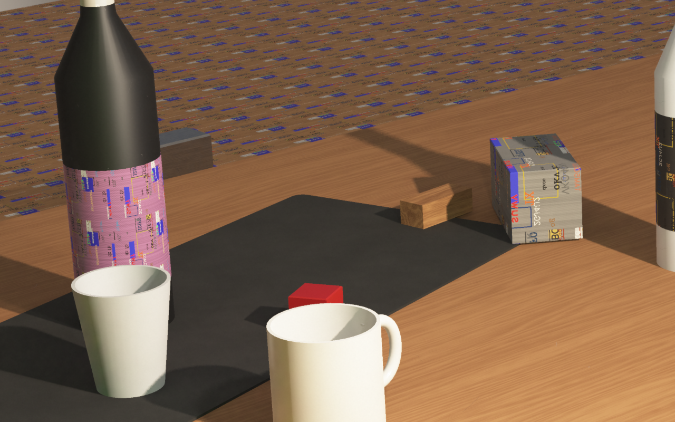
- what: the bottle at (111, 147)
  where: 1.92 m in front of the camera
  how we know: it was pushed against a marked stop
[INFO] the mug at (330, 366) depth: 1.66 m.
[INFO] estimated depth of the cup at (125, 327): 1.79 m.
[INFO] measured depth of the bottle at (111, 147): 1.92 m.
